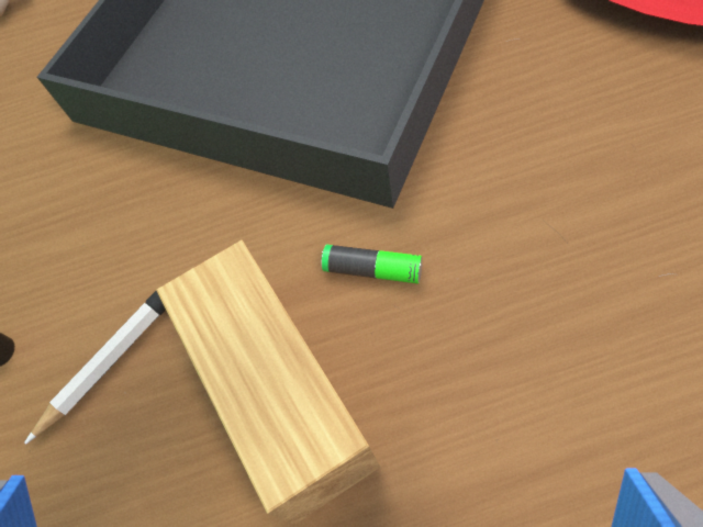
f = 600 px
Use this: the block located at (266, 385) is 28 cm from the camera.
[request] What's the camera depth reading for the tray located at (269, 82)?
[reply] 44.5 cm
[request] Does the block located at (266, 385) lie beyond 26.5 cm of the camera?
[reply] yes
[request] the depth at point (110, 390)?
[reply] 35.1 cm
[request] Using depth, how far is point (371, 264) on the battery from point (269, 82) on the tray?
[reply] 18 cm
